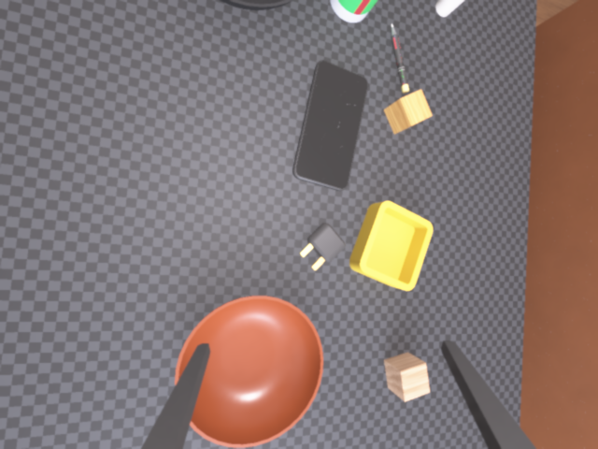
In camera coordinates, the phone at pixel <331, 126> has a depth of 39 cm.
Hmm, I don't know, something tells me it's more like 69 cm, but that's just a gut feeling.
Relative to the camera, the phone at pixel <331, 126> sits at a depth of 39 cm.
